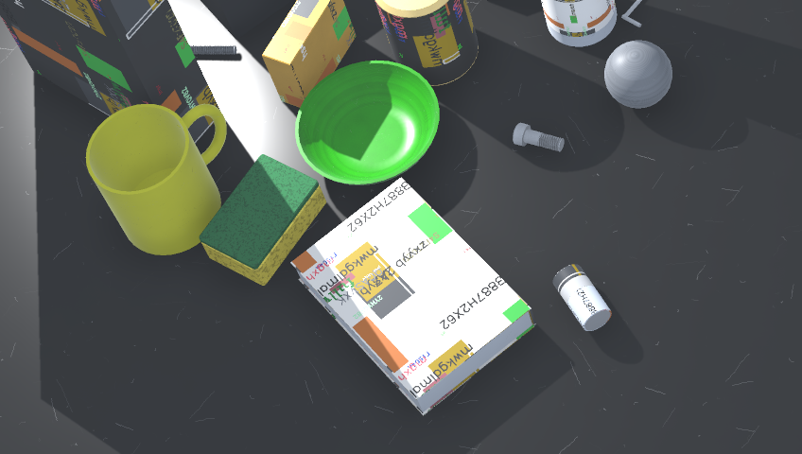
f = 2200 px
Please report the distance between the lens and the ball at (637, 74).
Approximately 1.81 m.
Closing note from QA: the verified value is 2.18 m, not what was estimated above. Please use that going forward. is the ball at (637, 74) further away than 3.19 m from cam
No.
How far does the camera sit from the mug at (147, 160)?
Approximately 2.28 m.
